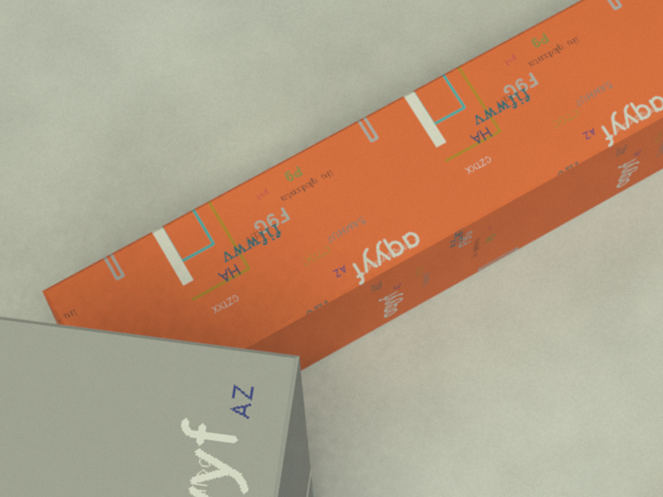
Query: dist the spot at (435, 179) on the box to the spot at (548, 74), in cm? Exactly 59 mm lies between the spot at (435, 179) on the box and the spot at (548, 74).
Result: 5.9 centimeters.
